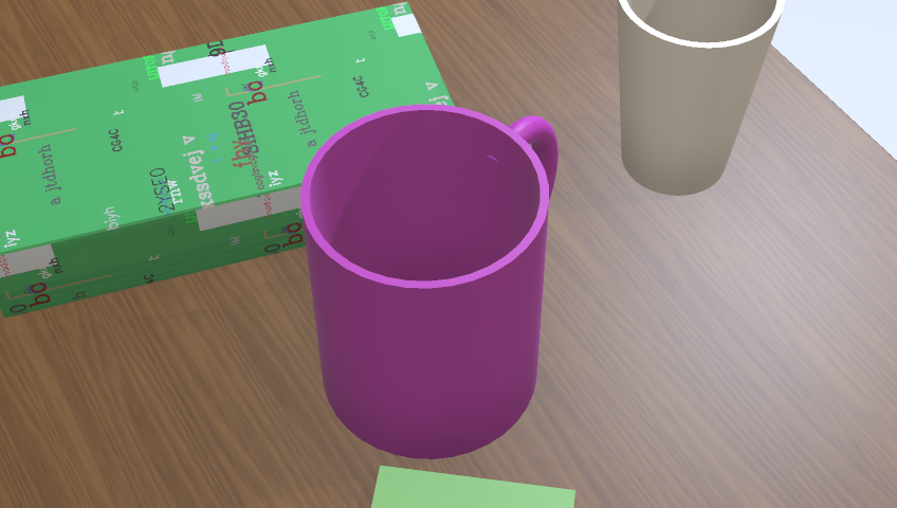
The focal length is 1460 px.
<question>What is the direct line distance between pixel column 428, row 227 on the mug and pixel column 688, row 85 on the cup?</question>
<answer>115 mm</answer>
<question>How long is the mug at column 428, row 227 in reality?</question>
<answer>130 mm</answer>
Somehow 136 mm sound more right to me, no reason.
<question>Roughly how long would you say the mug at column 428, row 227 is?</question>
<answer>130 mm</answer>
